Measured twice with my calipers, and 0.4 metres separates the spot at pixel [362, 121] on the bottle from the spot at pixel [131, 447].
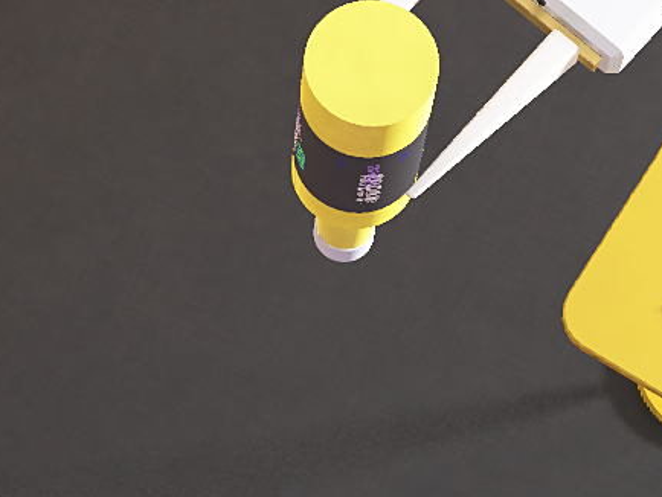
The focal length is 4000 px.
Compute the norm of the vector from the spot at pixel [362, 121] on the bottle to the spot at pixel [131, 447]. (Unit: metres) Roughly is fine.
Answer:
0.4 metres.
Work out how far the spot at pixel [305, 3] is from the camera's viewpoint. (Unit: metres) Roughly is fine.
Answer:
2.1 metres.
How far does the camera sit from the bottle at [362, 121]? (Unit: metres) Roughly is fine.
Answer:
1.7 metres.
